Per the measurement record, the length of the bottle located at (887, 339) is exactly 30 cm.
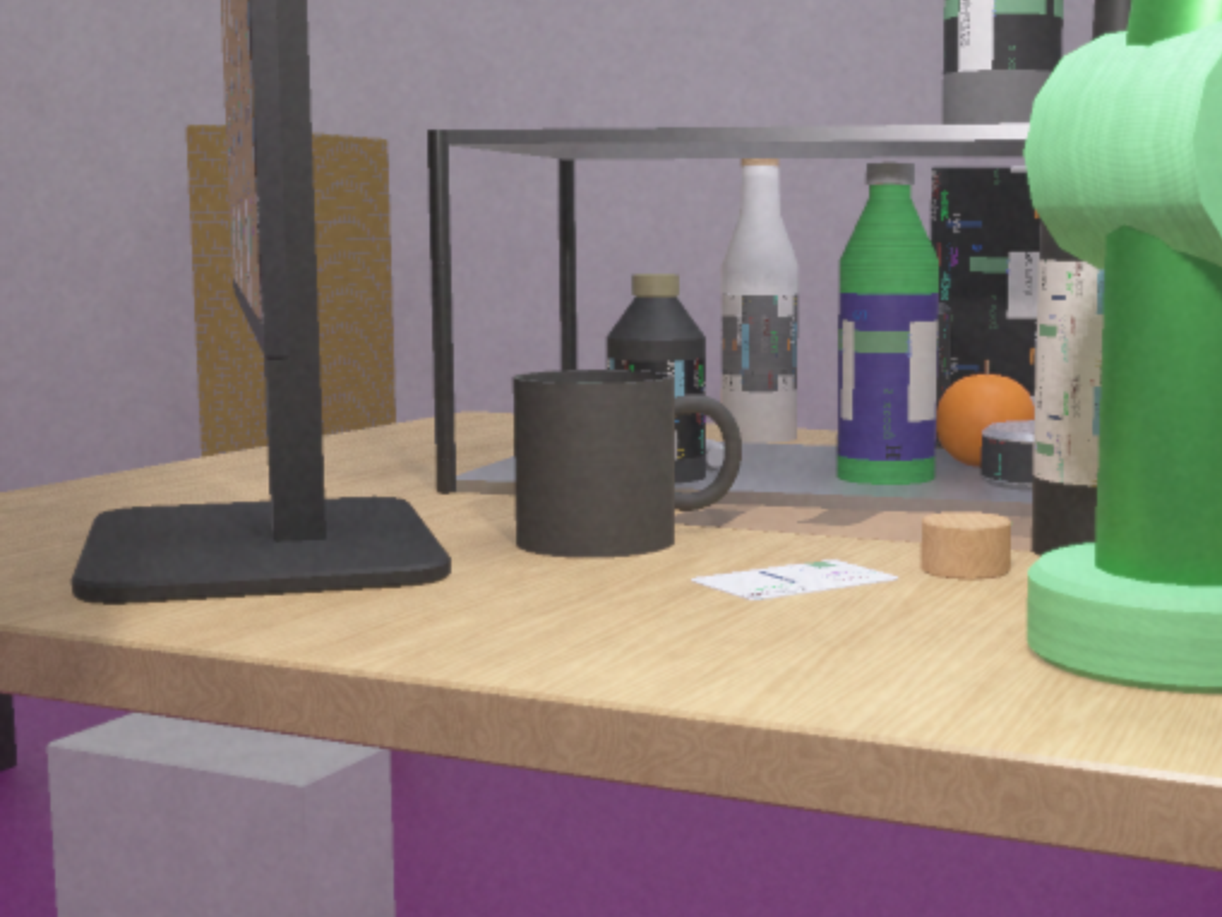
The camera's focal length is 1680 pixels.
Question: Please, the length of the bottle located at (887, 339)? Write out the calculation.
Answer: Actual size ≈ 30.0 cm, as given
No estimate is needed, so the answer is 30.0 cm.
